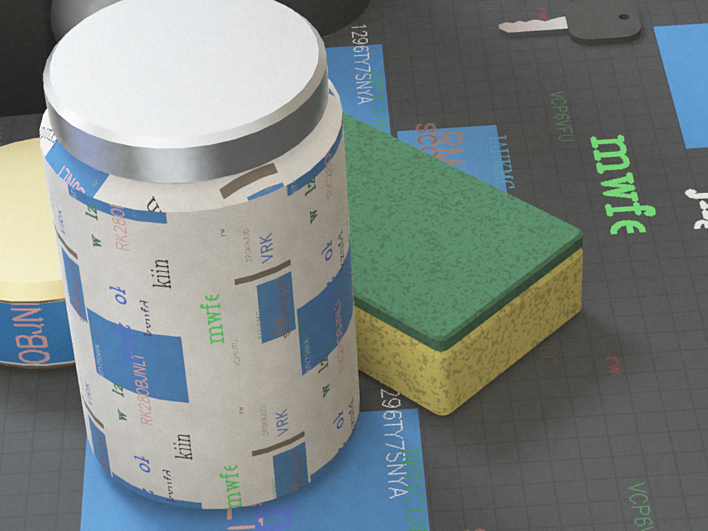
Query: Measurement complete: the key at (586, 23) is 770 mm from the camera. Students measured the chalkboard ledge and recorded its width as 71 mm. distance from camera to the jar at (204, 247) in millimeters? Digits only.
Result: 541
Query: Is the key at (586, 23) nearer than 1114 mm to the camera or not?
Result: yes
